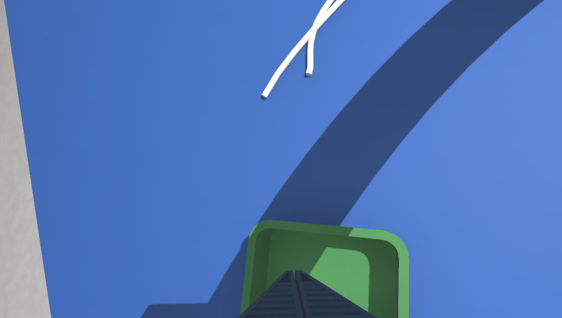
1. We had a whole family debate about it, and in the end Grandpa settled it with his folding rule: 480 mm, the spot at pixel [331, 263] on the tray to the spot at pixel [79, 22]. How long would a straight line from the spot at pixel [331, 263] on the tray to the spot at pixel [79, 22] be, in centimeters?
48 cm.
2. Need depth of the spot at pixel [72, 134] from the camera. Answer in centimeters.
39.2 cm.
